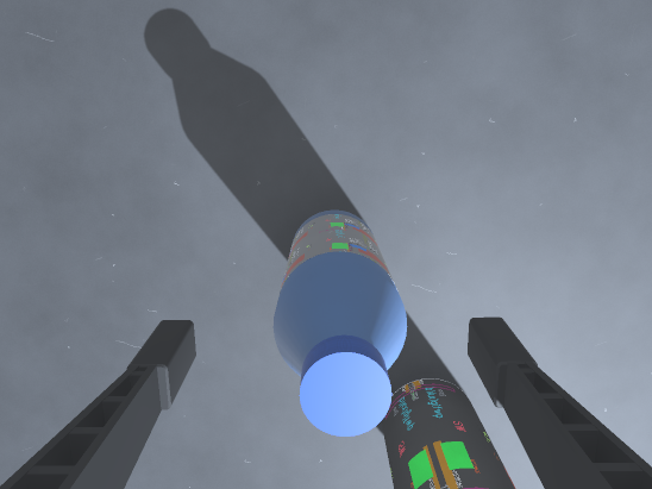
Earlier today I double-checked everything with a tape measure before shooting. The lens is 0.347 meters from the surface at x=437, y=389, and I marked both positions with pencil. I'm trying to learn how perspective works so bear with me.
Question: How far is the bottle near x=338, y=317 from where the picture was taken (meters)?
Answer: 0.189

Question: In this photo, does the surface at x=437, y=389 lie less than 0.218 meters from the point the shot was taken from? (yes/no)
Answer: No

